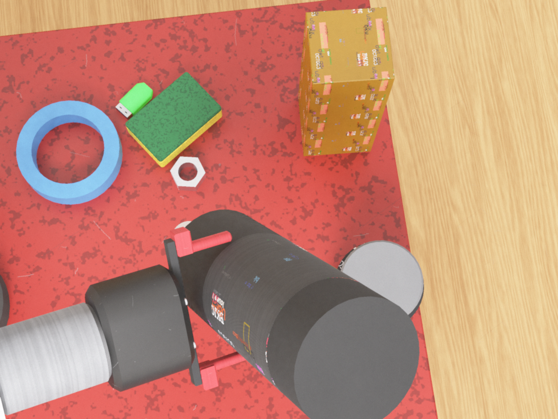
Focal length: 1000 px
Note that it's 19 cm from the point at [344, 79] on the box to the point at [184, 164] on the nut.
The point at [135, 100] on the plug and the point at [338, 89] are 21 cm apart.
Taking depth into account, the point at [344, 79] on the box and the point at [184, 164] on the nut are 19 cm apart.
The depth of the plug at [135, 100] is 82 cm.
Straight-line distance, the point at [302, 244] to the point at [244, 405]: 13 cm.
